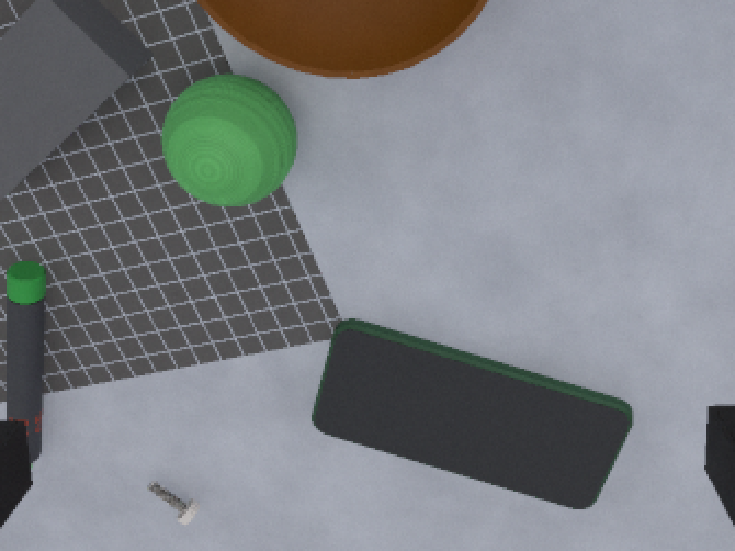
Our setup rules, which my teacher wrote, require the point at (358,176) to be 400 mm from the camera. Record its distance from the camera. About 479 mm.
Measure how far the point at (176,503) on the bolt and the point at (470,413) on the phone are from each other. About 187 mm.
